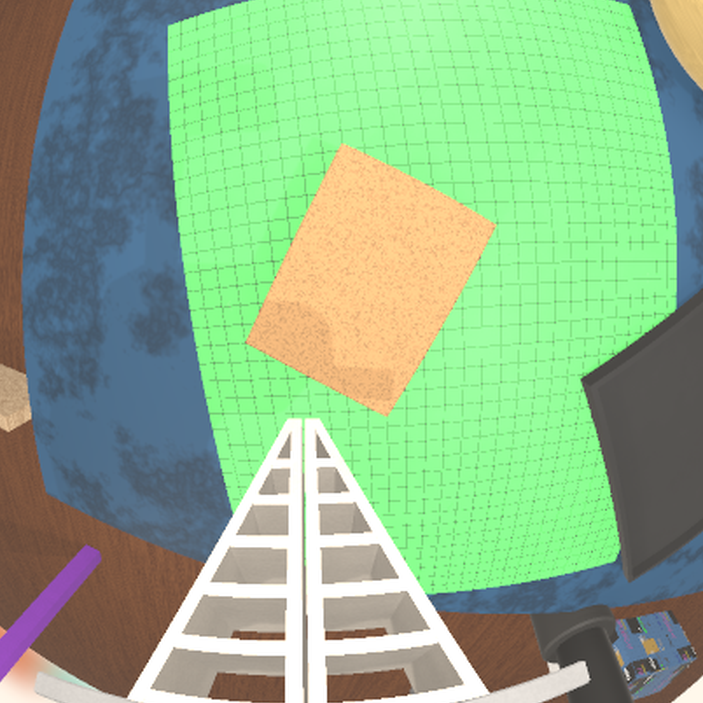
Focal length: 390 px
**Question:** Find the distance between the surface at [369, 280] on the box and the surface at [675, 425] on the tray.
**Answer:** About 11 inches.

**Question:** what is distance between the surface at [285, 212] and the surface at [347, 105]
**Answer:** Around 3 inches.

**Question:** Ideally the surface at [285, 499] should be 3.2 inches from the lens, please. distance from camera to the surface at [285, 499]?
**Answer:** Estimated at 3.4 inches.

